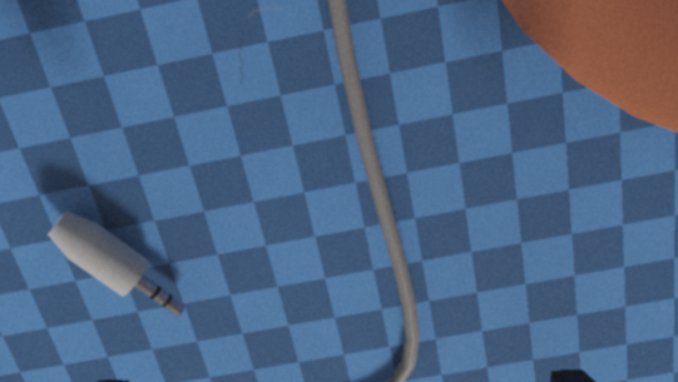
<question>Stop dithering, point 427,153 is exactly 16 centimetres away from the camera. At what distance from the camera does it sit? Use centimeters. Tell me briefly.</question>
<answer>It's 16 centimetres away.</answer>
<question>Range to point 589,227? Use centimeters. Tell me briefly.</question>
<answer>17 centimetres.</answer>
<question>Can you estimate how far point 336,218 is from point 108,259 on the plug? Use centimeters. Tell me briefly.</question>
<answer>Straight line: 5.3 centimetres.</answer>
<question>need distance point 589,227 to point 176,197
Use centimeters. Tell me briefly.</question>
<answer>9.7 centimetres</answer>
